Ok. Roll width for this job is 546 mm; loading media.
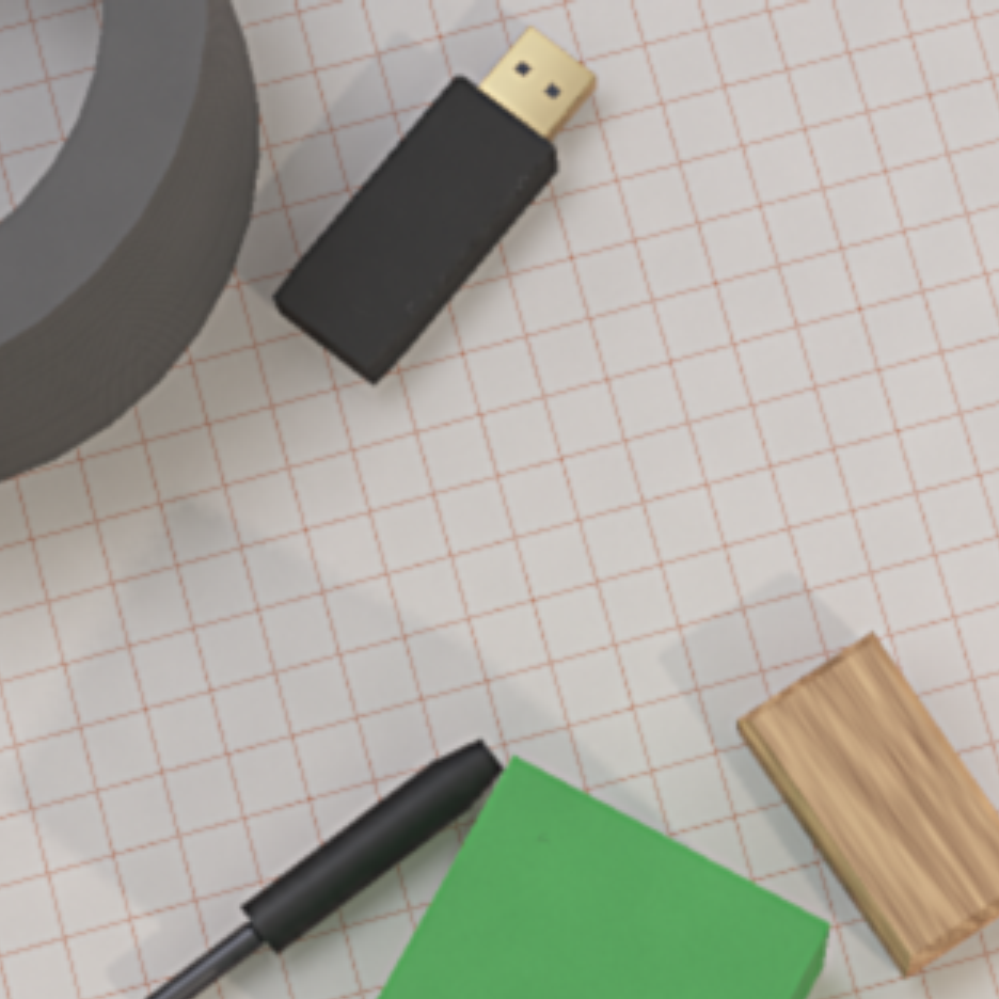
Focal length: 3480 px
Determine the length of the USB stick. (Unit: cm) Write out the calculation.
Distance ≈ 47.6 cm
Endpoints: (321, 344), (565, 51)
Size in pixels = √((565 − 321)² + (344 − 51)²) = 381 px
True size = distance × size in pixels ÷ focal length = 47.6 × 381 ÷ 3480 = 5.2 cm
